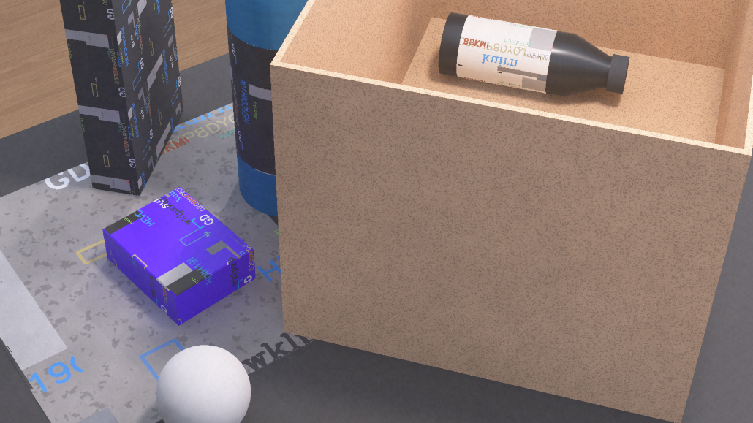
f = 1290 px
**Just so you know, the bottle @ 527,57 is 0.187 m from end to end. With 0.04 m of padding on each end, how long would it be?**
0.267 m

